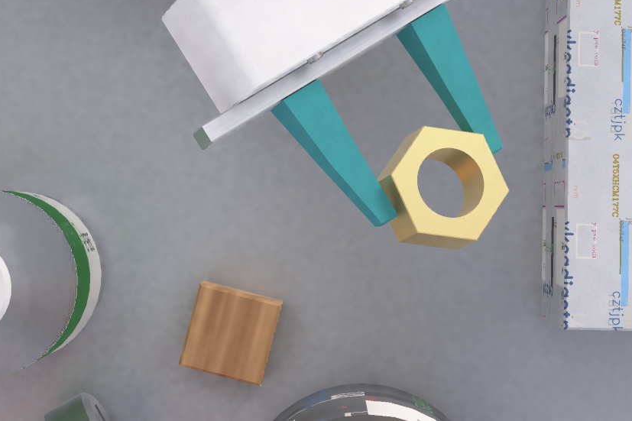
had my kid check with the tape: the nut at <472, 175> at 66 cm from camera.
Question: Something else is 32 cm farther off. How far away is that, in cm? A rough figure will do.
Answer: 98

